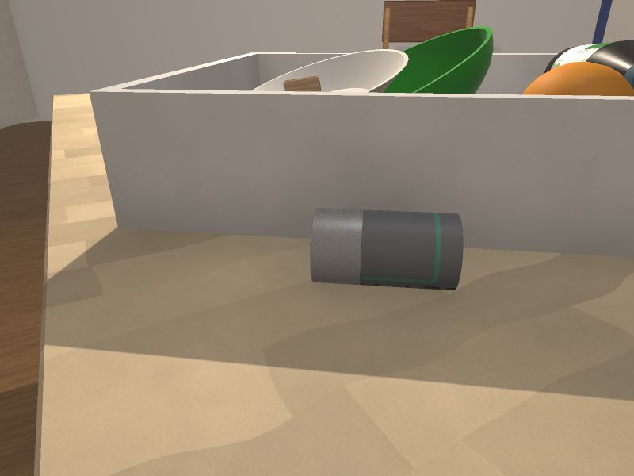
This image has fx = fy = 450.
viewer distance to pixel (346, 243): 7.2 inches
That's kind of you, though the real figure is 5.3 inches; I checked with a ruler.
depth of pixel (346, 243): 5.3 inches
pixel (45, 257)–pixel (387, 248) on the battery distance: 5 inches
